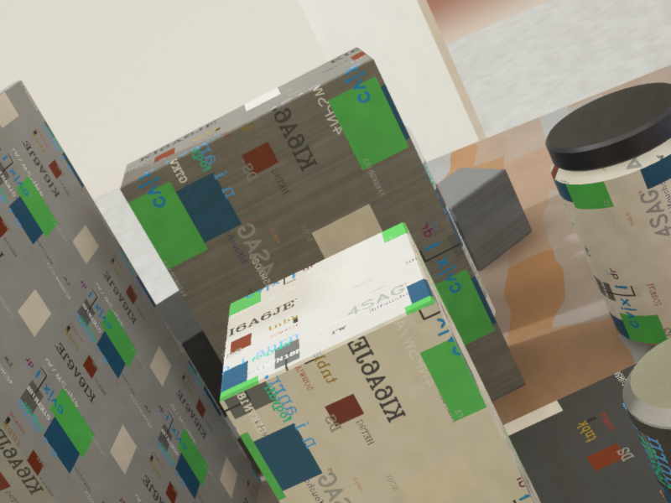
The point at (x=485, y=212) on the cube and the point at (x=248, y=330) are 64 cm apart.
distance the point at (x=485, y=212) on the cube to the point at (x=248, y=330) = 64 cm
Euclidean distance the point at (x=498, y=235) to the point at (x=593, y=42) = 432 cm
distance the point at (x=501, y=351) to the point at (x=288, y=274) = 18 cm
